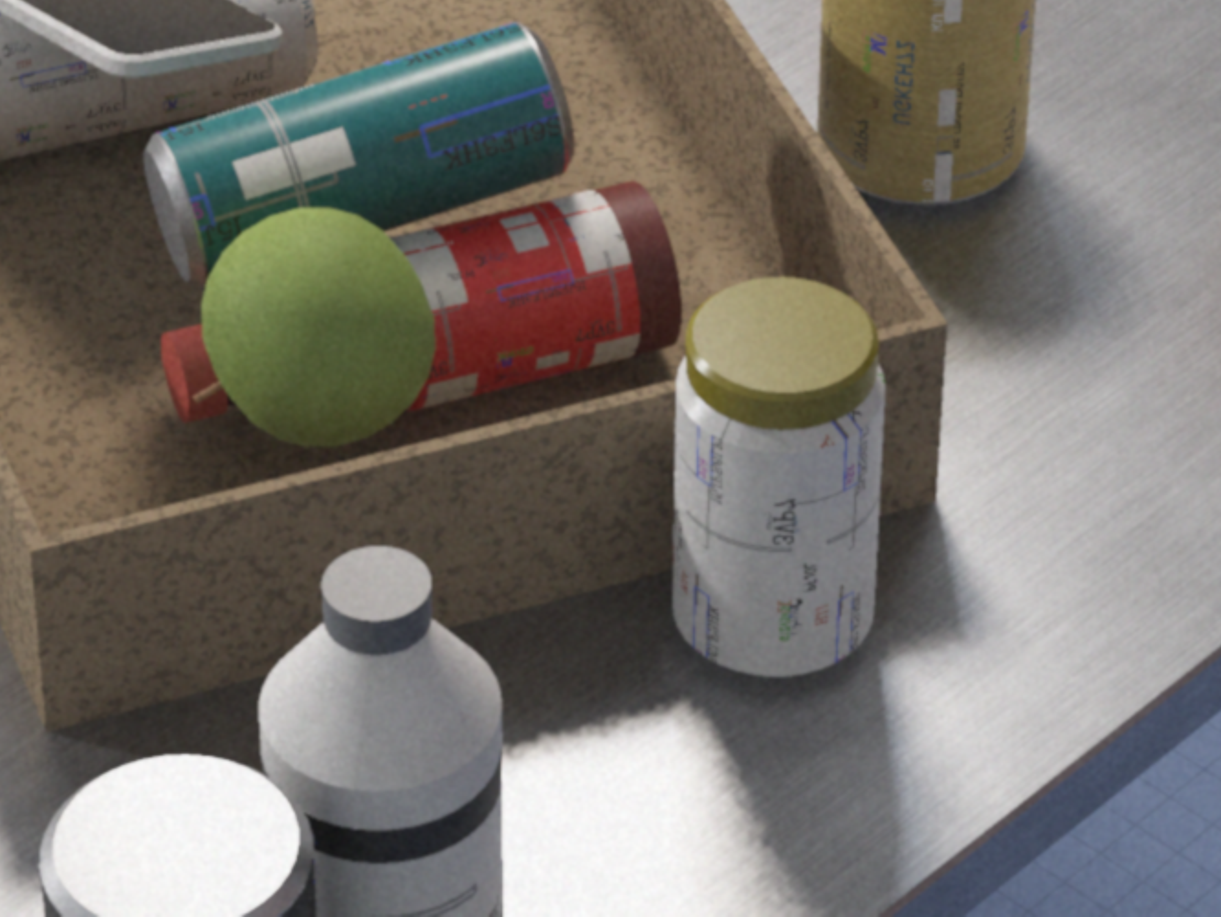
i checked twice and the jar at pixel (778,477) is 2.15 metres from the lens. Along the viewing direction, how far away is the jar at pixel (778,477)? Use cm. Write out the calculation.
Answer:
Distance = 215.0 cm (from the question)
No estimate is needed, so the answer is 215.0 cm.
